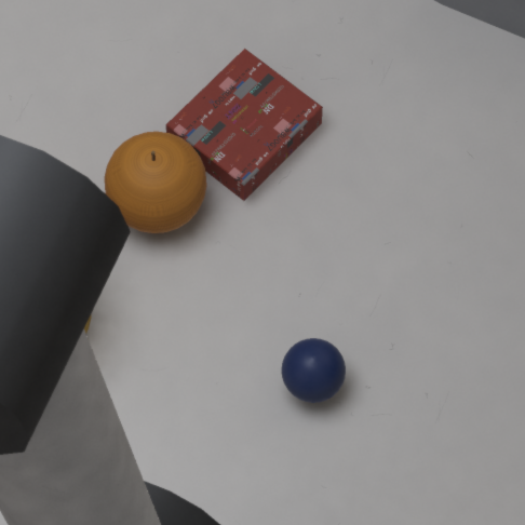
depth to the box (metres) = 1.53
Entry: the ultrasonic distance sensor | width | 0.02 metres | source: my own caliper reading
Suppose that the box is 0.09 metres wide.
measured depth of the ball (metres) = 1.5
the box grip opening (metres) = 0.09
